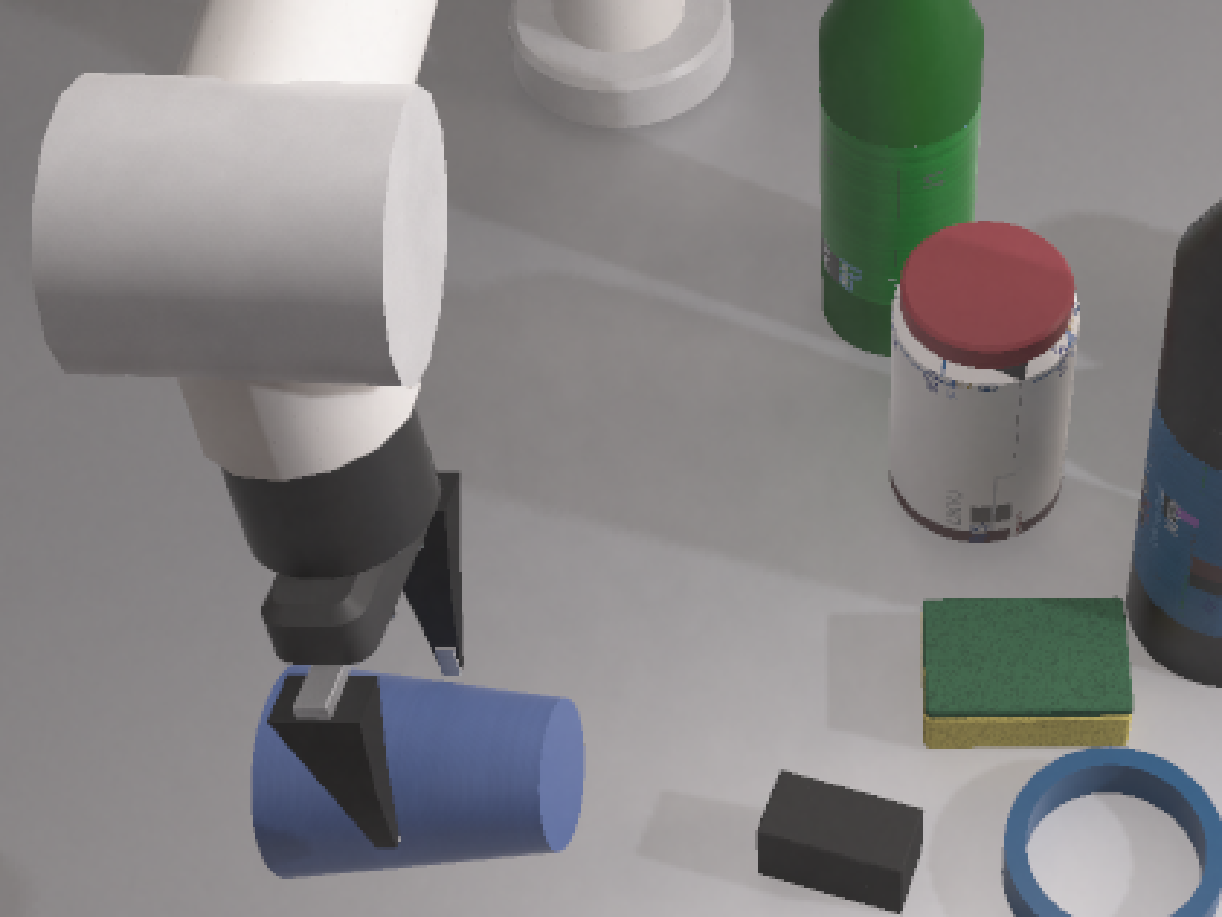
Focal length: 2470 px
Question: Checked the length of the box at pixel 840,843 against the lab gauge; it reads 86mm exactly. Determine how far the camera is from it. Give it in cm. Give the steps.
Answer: Actual size ≈ 8.6 cm (from the question)
Opposite edges: (760, 818), (916, 863)
Apparent size = √((916 − 760)² + (863 − 818)²) = 162 px
Distance = focal length × actual size / apparent size = 2470 × 8.6 / 162 = 131.1 cm
